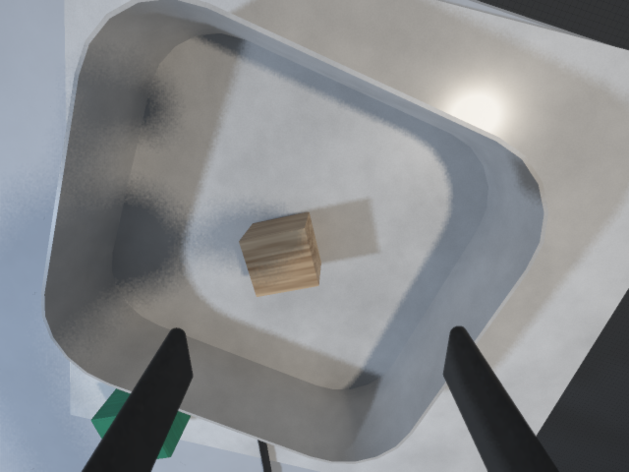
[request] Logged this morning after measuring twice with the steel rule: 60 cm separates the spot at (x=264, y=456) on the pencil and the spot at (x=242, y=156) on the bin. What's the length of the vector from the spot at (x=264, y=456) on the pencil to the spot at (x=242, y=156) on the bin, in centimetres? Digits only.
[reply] 60
